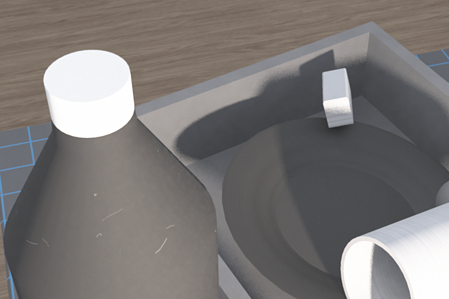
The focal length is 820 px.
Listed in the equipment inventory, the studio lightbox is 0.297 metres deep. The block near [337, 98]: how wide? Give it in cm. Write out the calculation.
Distance from the camera ~ 63.9 cm
Edges: (323, 100), (351, 95)
Span in pixels = sqrt((351 - 323)**2 + (100 - 95)**2) = 28 px
Physical span = distance from the camera * span in pixels / focal length = 63.9 * 28 / 820 = 2.2 cm
